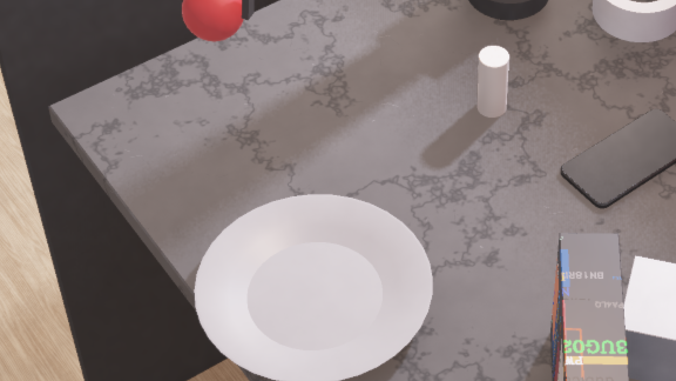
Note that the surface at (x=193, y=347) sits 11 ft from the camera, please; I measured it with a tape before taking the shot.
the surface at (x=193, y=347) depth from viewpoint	11 ft.
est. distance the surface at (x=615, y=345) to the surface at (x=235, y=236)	2 ft.
